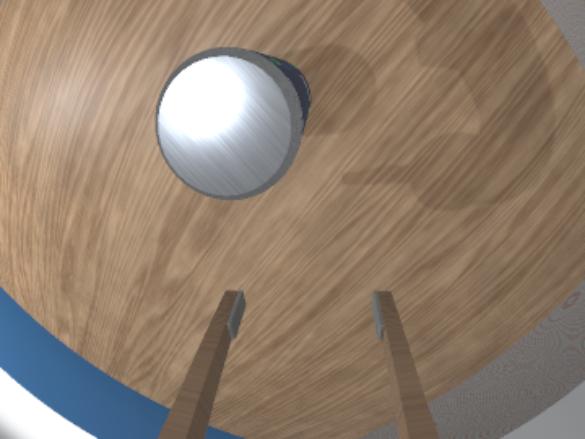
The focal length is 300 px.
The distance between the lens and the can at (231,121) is 11 cm.
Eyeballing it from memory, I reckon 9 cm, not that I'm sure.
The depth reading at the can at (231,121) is 11 cm.
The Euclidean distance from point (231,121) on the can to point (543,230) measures 34 cm.
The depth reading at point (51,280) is 36 cm.
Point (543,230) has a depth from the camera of 25 cm.
